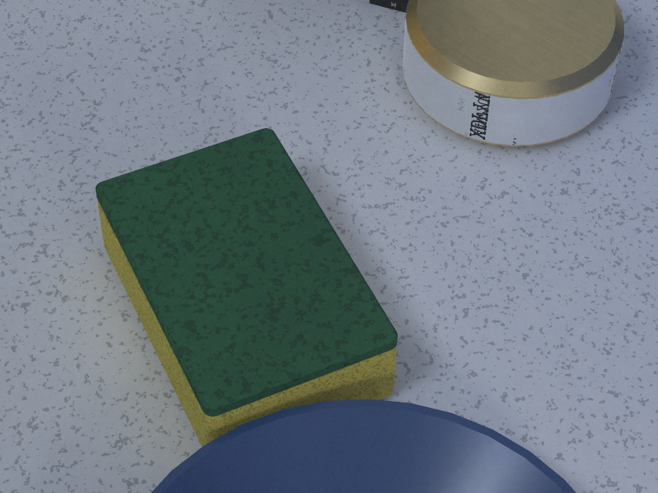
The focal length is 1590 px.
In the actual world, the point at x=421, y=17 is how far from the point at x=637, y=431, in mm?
The straight-line distance between the point at x=421, y=17 and the point at x=637, y=431 is 183 mm.

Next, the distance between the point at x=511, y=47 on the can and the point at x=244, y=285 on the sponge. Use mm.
Between the point at x=511, y=47 on the can and the point at x=244, y=285 on the sponge, the distance is 151 mm.

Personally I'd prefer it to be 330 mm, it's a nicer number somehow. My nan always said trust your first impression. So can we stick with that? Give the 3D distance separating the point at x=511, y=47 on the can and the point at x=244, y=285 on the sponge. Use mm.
The direct distance between the point at x=511, y=47 on the can and the point at x=244, y=285 on the sponge works out to 151 mm.

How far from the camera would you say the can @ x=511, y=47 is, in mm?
The z-distance from the camera to the can @ x=511, y=47 is 606 mm.

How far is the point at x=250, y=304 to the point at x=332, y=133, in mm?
Measured in 3D, the distance from the point at x=250, y=304 to the point at x=332, y=133 is 119 mm.

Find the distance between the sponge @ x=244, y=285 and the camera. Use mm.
Relative to the camera, the sponge @ x=244, y=285 sits at a depth of 532 mm.

